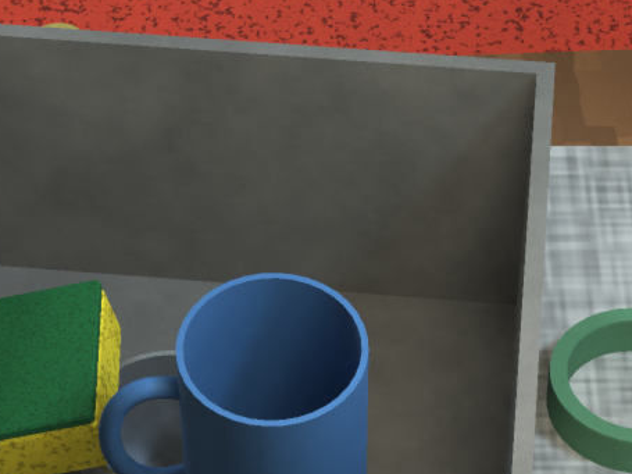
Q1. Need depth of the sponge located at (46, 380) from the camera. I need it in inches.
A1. 51.6 inches.

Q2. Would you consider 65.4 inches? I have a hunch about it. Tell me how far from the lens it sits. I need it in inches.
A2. 51.6 inches.

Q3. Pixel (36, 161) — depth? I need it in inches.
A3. 57.7 inches.

